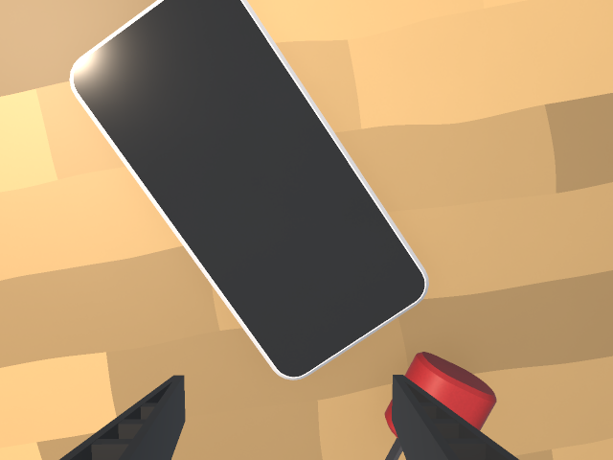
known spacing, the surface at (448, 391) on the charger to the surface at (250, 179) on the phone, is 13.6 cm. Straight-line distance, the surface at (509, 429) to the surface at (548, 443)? About 2.3 cm.
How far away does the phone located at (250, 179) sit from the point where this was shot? About 23.4 cm.
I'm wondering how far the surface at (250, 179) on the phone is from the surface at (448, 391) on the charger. 13.6 cm.
